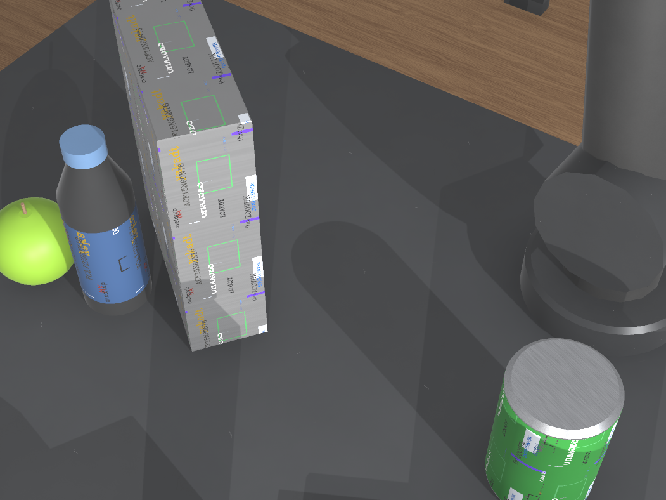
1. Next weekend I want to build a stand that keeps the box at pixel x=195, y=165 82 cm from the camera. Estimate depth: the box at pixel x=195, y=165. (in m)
0.648 meters
